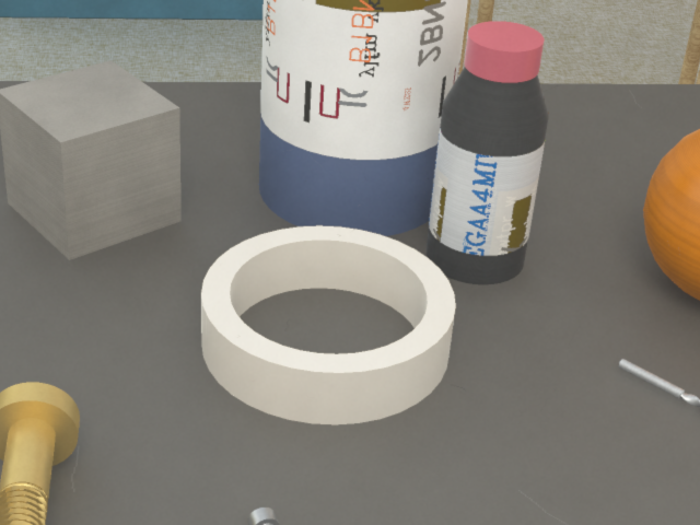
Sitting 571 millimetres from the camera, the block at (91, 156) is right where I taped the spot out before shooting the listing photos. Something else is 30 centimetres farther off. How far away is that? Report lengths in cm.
87.1
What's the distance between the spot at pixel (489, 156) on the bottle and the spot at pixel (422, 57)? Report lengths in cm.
5.9
